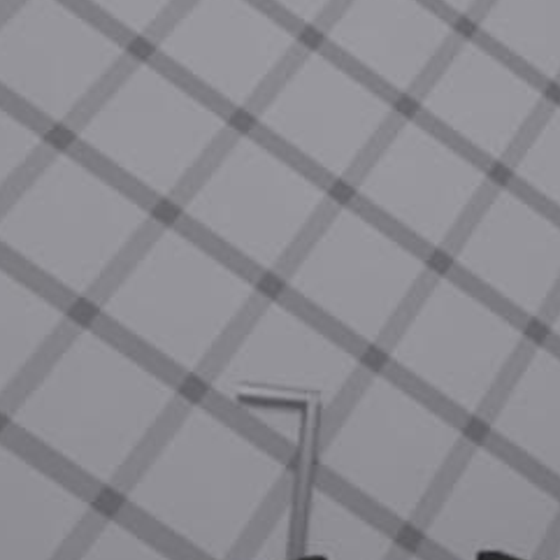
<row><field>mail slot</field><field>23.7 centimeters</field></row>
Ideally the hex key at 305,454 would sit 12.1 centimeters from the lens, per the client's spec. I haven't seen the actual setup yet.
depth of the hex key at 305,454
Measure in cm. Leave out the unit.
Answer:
16.4
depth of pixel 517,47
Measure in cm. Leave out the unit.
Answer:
19.6
